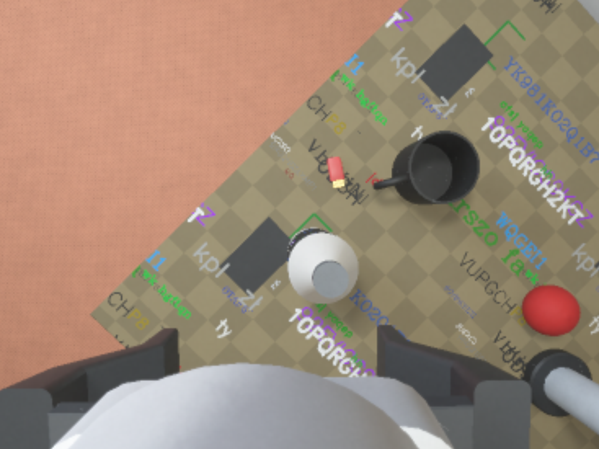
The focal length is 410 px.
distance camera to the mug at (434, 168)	0.552 m
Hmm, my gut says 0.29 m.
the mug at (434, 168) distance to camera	0.552 m
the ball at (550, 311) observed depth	0.506 m
